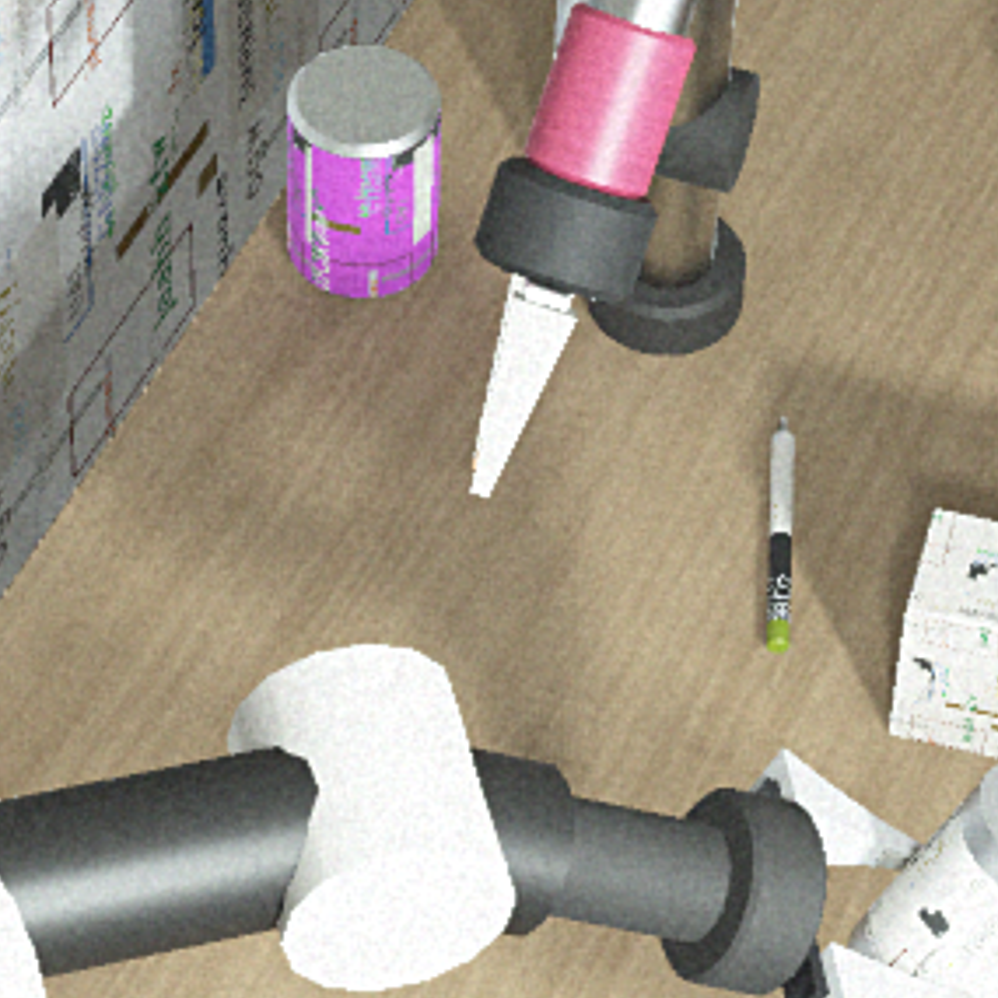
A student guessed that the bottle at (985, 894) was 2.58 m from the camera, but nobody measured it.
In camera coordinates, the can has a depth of 2.61 m.
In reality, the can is 0.07 m wide.
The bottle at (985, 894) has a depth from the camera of 2.13 m.
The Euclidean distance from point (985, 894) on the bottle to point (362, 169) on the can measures 0.63 m.
